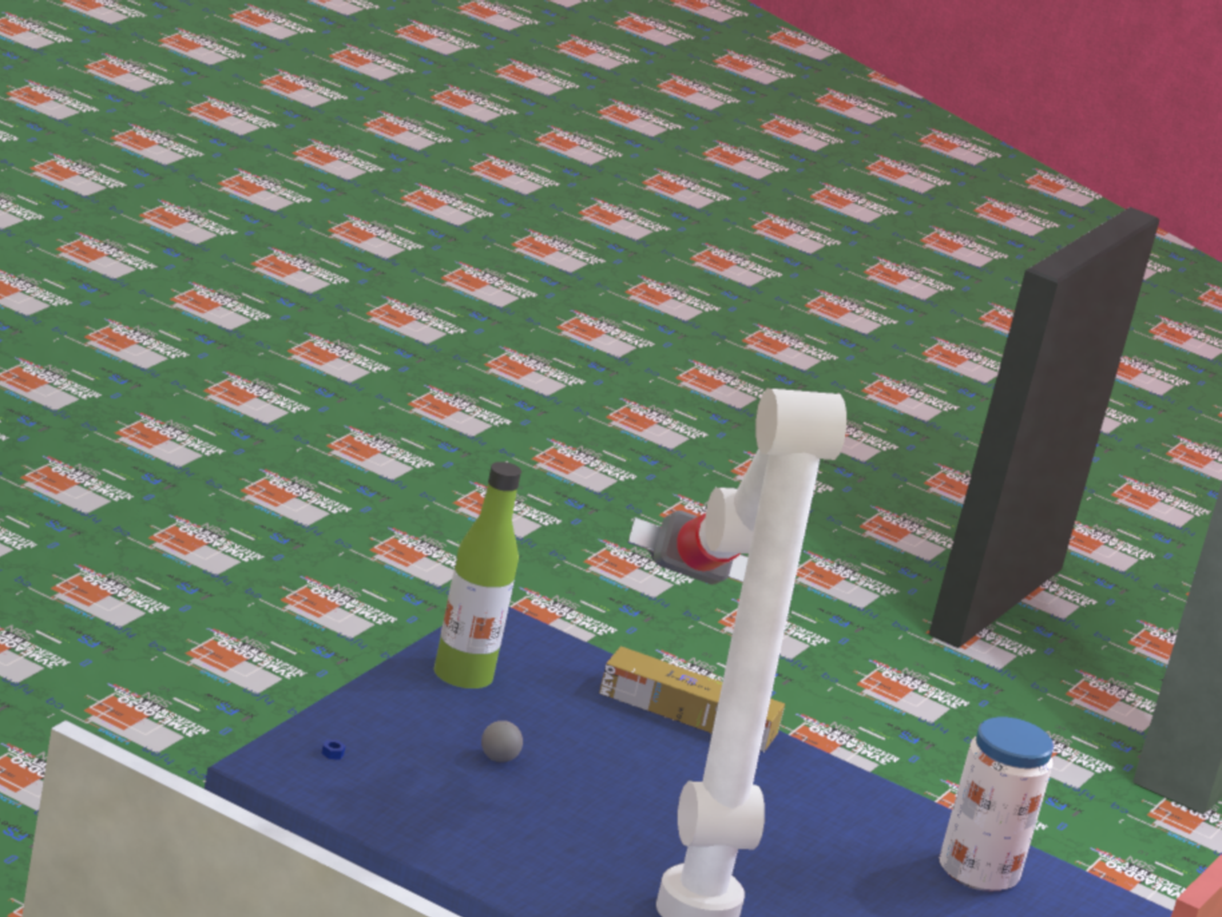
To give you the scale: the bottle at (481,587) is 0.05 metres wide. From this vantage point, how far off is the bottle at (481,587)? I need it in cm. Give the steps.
Actual size ≈ 5.0 cm (your figure)
Opposite edges: (455, 568), (513, 580)
Size in the image = √((513 - 455)² + (580 - 568)²) = 59 px
Focal length ≈ 4070 px
Depth = focal length · actual size / size in the image = 4070 · 5.0 / 59 = 344.9 cm
